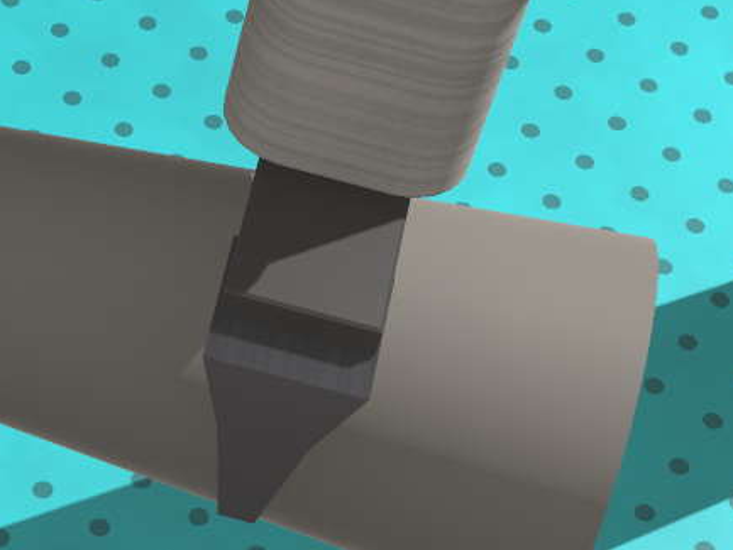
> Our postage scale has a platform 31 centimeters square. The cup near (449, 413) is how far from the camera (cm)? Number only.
44
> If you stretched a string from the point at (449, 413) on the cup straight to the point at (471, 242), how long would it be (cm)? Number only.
3
